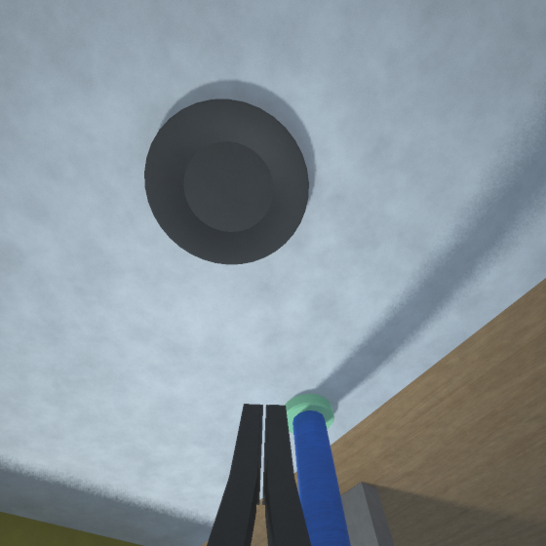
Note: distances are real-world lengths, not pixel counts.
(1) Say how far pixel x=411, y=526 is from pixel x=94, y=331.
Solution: Around 2719 millimetres.
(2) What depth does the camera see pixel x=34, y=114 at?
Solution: Around 305 millimetres.
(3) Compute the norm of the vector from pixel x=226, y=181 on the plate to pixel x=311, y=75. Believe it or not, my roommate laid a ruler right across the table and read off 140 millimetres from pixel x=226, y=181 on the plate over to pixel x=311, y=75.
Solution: 140 millimetres.
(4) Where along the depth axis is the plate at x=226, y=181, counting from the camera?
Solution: Around 351 millimetres.
